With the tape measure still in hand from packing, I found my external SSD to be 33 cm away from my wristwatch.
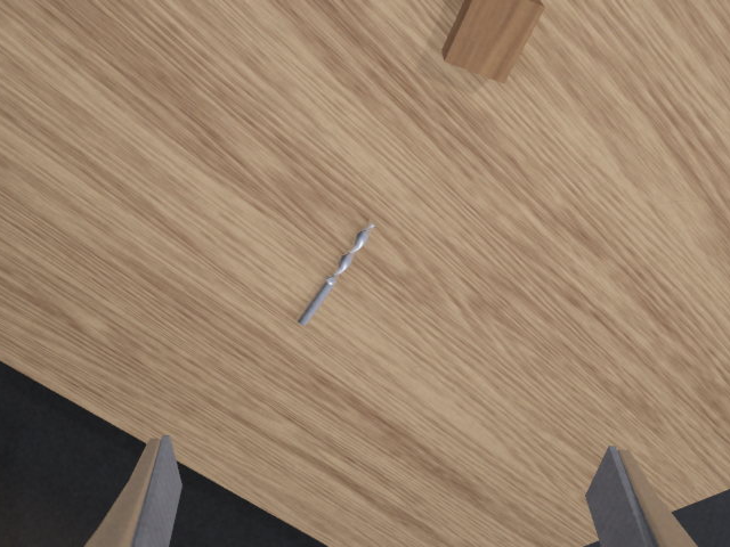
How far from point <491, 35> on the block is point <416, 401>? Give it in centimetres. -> 26.2 cm or so.
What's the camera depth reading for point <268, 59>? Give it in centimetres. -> Roughly 31.4 cm from the viewpoint.
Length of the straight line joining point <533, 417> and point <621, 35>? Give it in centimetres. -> ~26.8 cm
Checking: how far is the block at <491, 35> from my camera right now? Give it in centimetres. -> It's about 29.1 cm away.
